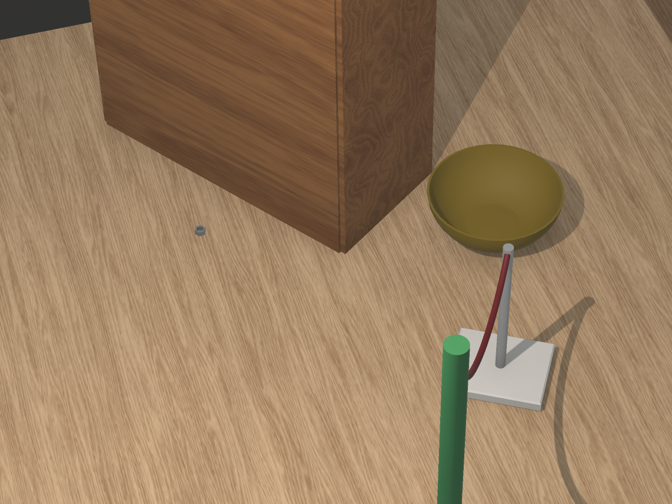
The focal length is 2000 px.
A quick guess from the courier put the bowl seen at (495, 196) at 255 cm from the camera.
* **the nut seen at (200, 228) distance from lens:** 262 cm
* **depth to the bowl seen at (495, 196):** 265 cm
